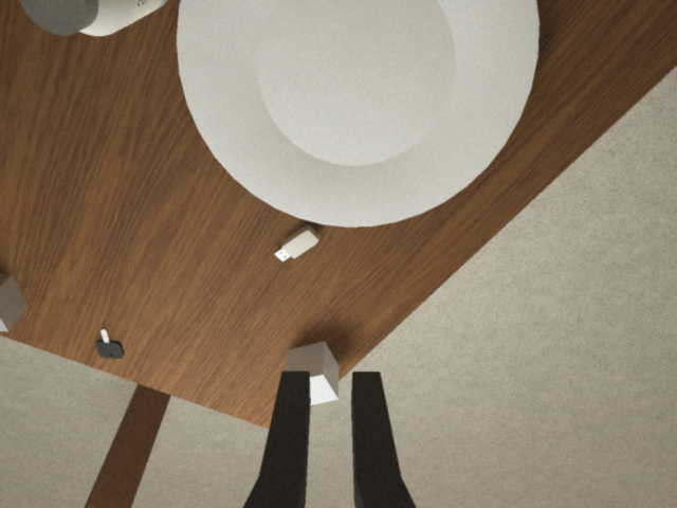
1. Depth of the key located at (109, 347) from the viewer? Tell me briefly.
Looks like 511 mm.
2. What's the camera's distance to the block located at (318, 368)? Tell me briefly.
Somewhere near 477 mm.
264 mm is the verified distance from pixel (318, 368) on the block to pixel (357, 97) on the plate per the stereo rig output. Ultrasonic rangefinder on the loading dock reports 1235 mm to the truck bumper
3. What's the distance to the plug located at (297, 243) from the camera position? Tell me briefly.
The depth is 386 mm.
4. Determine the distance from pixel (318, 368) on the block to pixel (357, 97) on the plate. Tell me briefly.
Straight line: 264 mm.
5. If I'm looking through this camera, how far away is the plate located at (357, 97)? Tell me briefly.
That's 314 mm.
